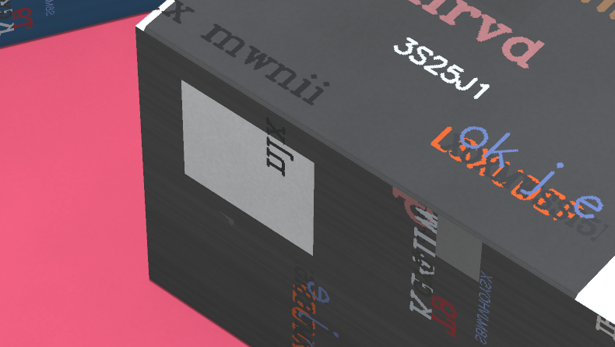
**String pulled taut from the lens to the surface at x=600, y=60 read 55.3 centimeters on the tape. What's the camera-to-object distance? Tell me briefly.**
It's 55.3 centimeters away.

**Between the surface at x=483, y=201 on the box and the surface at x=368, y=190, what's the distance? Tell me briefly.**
It comes to 2.3 centimeters.

